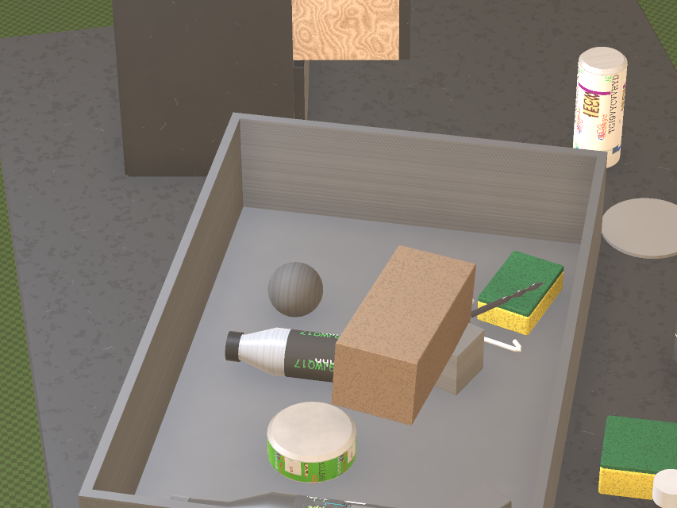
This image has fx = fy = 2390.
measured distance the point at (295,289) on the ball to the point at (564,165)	0.32 m
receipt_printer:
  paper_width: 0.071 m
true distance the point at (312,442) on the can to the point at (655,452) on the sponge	0.32 m
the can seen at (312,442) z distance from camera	2.26 m
